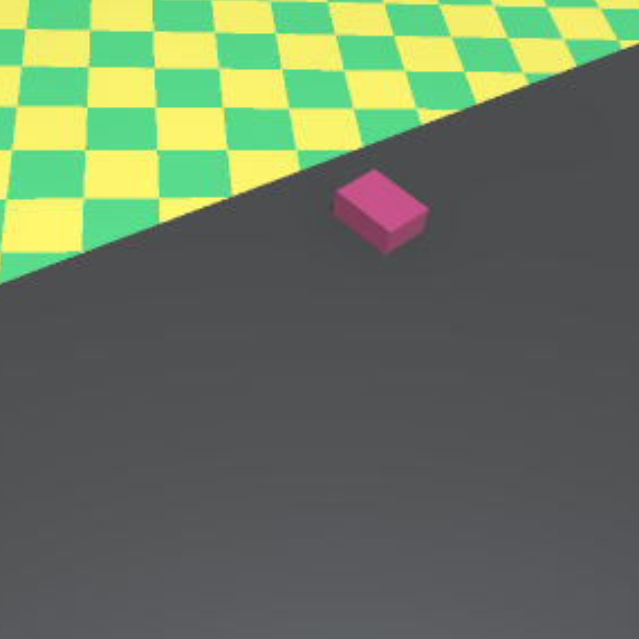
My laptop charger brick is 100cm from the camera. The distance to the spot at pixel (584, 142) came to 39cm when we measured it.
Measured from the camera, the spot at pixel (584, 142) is 39cm away.
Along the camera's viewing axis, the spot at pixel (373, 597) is 23.4cm out.
